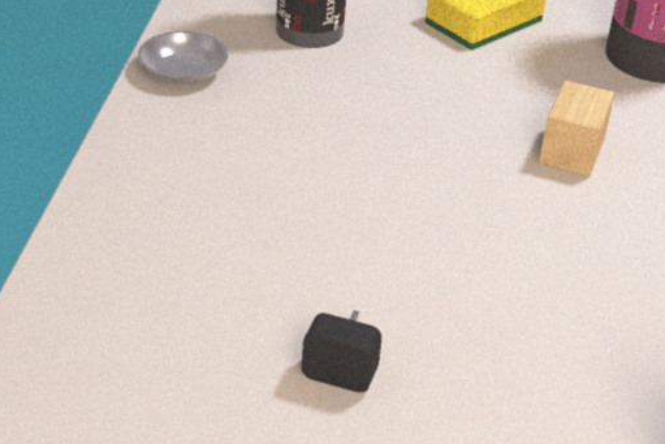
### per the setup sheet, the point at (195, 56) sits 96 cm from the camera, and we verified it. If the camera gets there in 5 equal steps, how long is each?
19.2 cm

